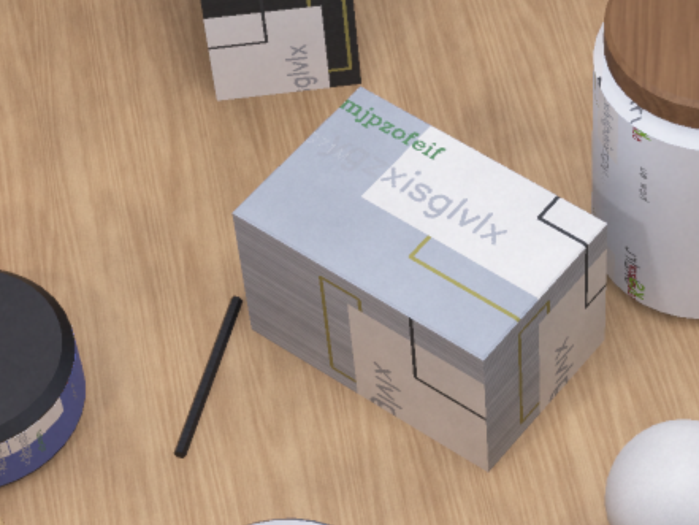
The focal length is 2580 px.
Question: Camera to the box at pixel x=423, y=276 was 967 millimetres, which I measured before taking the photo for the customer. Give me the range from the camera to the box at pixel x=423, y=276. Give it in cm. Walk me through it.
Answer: Depth ≈ 96.7 cm (as stated)
There's nothing to calculate: the depth is 96.7 cm.
